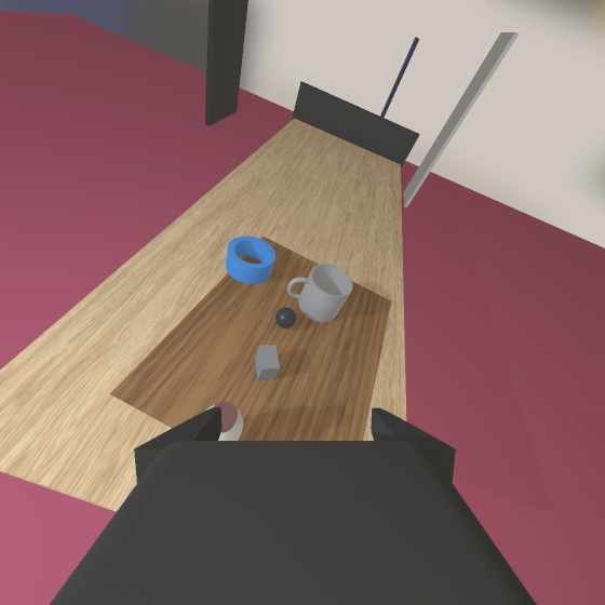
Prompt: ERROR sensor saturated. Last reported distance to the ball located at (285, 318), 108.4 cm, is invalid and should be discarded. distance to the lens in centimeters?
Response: about 52 cm

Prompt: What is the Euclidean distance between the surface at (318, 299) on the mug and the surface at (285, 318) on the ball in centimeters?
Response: about 7.6 cm

